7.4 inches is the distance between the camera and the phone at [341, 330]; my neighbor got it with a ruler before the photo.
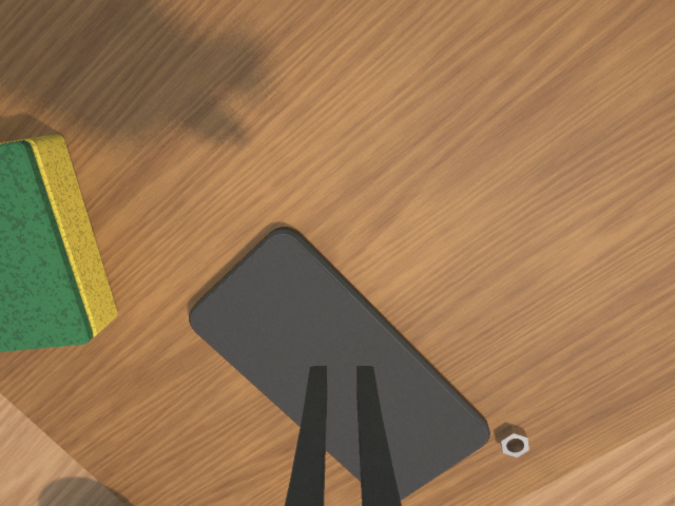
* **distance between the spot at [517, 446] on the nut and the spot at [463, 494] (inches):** 1.3
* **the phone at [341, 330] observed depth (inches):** 7.4
